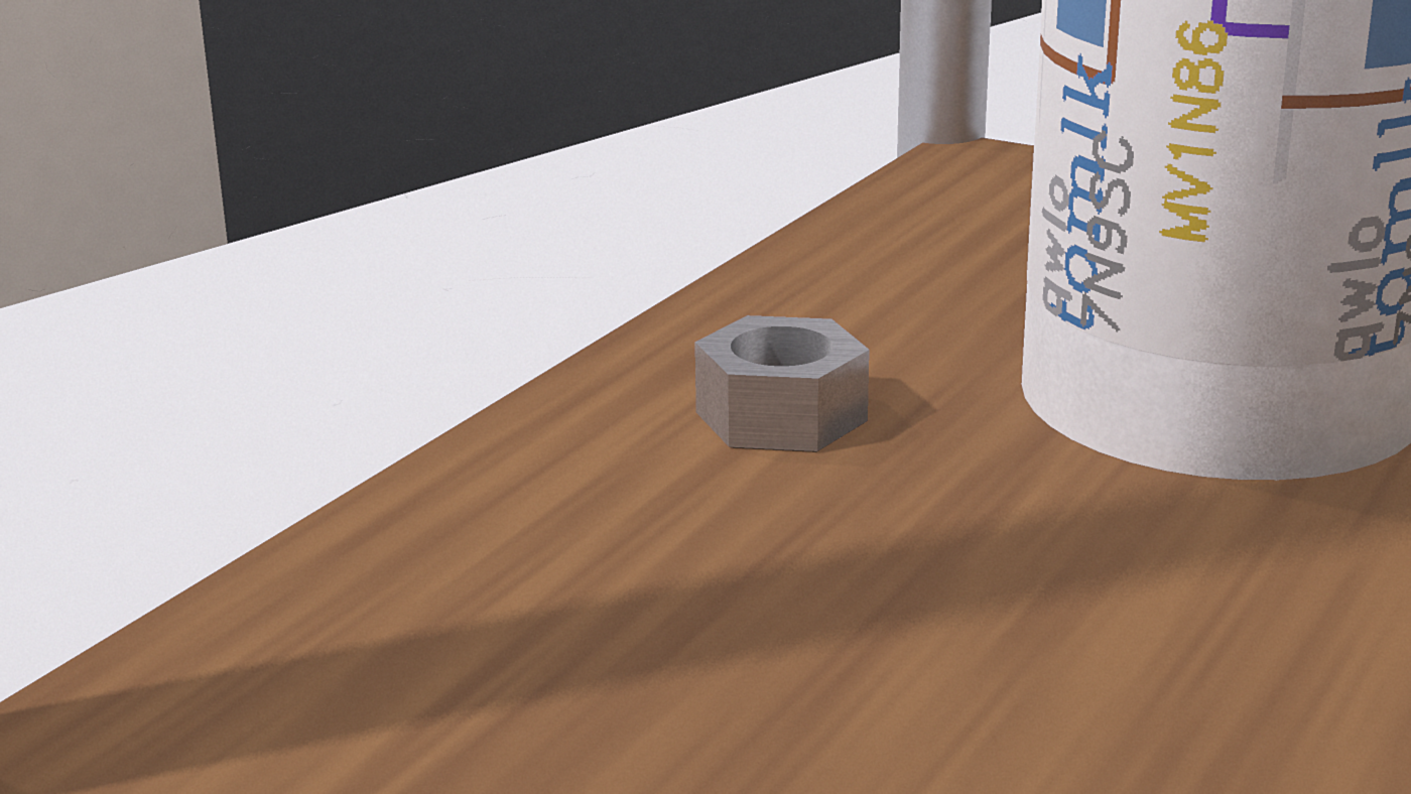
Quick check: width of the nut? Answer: Approx. 22 mm
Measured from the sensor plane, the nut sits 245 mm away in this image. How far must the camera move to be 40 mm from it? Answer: 205 mm
